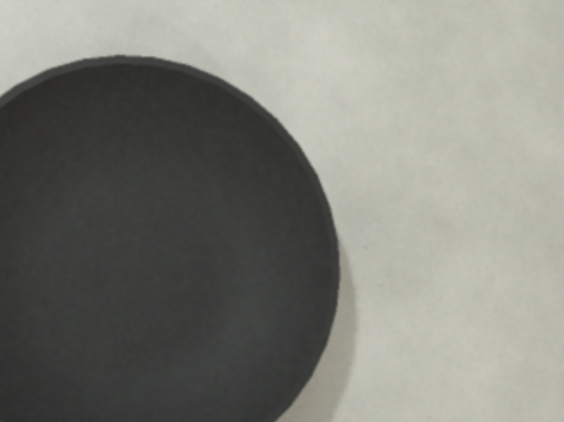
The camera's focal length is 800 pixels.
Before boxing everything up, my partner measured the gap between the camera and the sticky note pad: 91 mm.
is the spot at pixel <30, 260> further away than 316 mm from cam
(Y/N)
N
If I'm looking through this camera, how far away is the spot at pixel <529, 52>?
349 mm
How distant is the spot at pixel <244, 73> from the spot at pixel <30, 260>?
107 mm
